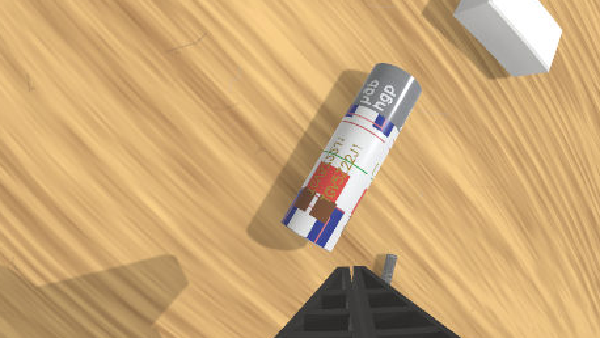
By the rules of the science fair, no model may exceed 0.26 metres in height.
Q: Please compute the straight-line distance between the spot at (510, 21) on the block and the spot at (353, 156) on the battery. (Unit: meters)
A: 0.094
